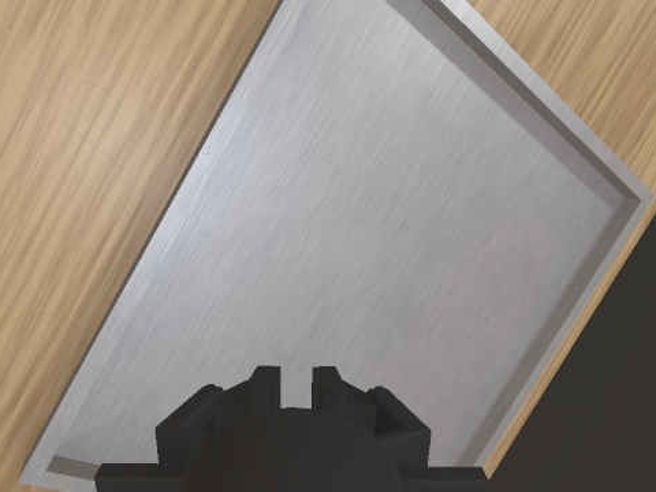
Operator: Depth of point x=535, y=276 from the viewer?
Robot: 26.6 cm
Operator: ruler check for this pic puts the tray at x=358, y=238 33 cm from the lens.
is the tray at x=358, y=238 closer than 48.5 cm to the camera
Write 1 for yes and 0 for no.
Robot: 1
